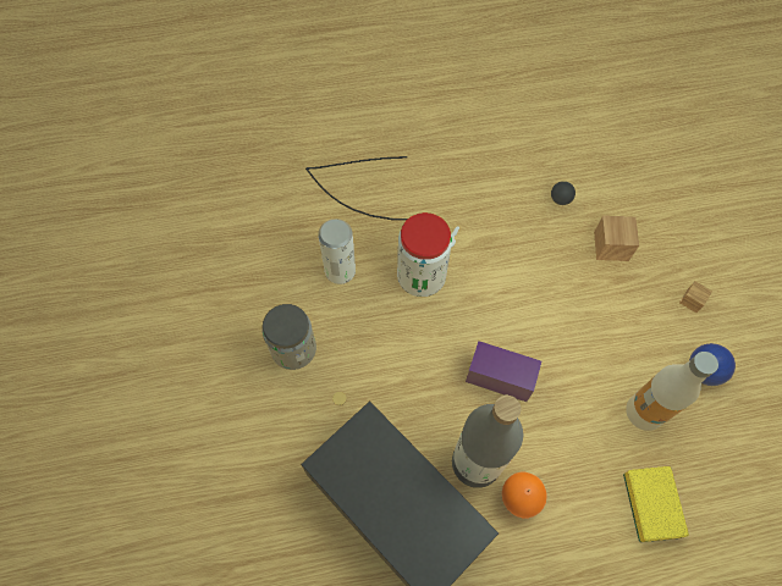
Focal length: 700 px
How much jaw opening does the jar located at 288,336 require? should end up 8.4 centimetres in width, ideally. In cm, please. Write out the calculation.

Distance ≈ 103.0 cm
Endpoints: (267, 344), (312, 329)
Span in pixels = √((312 - 267)² + (344 - 329)²) = 47 px
Actual span = distance · span in pixels / focal length = 103.0 · 47 / 700 = 6.9 cm
